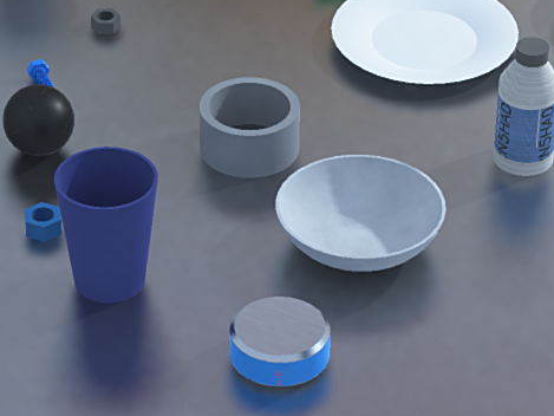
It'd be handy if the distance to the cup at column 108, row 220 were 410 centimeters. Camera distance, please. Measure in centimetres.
It's 230 cm away.
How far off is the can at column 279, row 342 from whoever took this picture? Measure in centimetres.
Approximately 228 cm.
